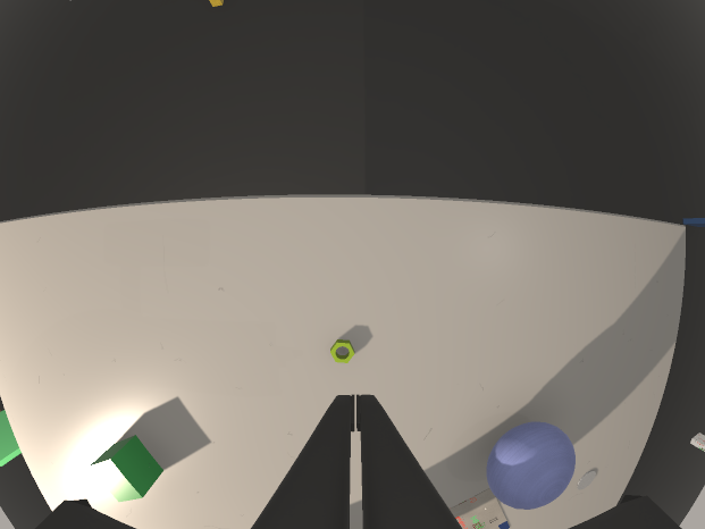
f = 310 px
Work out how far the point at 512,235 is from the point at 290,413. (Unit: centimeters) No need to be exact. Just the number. 19
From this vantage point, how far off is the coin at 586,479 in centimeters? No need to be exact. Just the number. 20
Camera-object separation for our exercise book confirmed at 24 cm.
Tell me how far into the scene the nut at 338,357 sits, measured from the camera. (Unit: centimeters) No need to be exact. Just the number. 18
